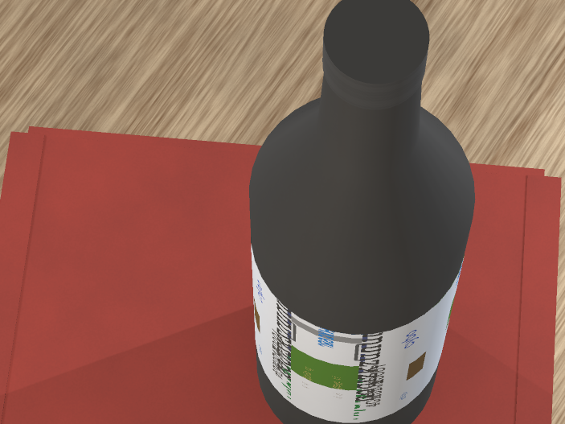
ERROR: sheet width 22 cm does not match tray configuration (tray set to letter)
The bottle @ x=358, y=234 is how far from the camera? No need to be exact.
63 cm
